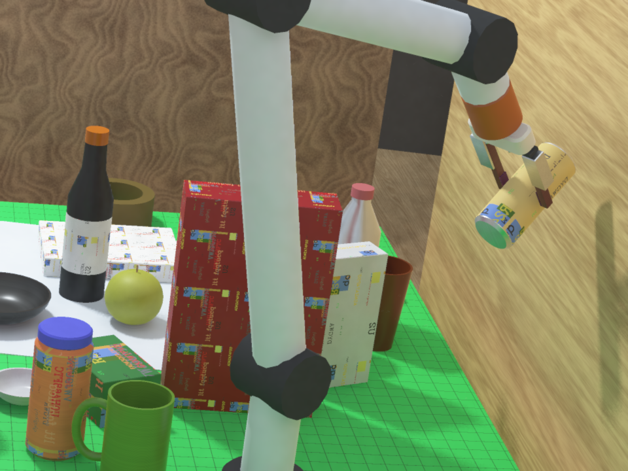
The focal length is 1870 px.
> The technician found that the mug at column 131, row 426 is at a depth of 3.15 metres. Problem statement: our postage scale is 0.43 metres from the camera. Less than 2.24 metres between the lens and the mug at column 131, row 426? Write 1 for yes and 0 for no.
0
